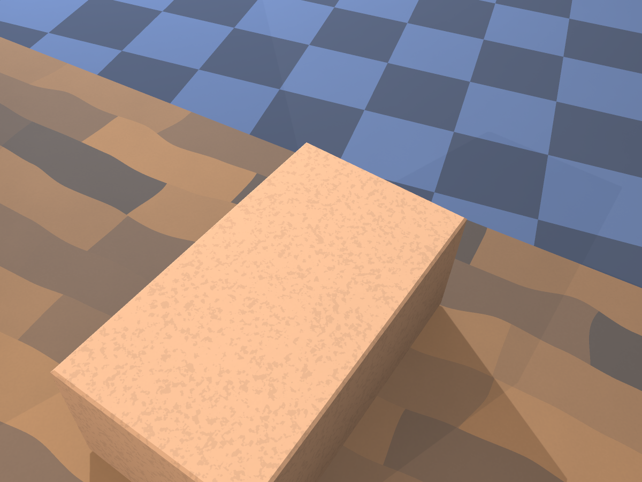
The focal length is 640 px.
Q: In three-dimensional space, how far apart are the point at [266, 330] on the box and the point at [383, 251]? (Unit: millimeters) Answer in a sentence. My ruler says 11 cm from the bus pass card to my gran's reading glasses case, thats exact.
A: Between the point at [266, 330] on the box and the point at [383, 251], the distance is 42mm.
